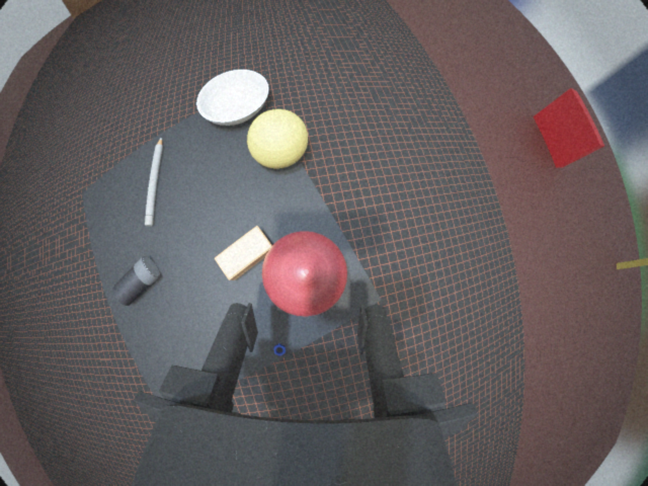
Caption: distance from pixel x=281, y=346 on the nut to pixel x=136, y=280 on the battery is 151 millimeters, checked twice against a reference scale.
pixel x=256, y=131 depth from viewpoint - 190 millimeters
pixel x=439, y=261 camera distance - 243 millimeters
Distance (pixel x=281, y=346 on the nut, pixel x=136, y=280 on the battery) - 151 millimeters
